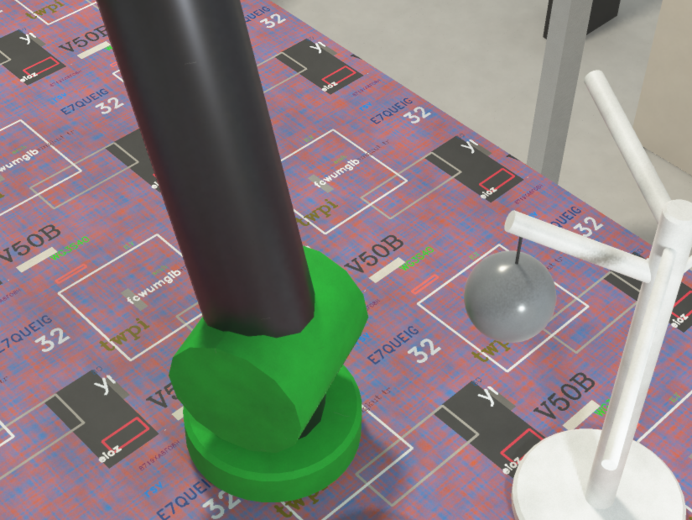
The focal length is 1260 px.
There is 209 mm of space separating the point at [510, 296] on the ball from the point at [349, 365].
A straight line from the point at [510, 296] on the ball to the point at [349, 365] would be 209 mm long.
